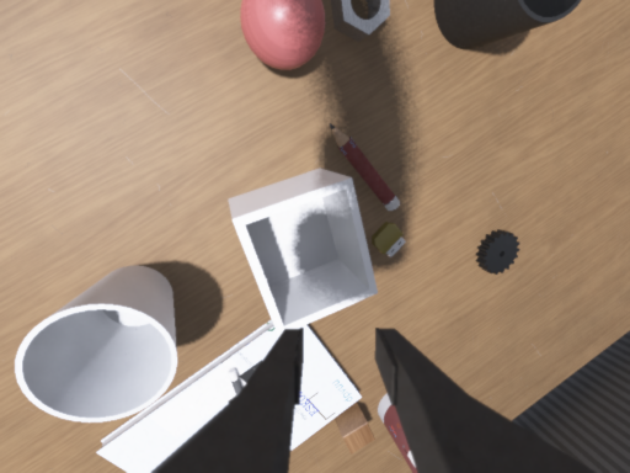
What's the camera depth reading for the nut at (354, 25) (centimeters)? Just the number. 23.1
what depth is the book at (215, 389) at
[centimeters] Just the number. 29.8
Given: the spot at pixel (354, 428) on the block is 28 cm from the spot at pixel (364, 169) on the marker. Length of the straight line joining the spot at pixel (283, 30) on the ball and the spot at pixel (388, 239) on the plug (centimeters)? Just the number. 19.6
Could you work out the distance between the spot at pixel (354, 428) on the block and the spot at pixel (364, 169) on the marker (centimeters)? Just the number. 28
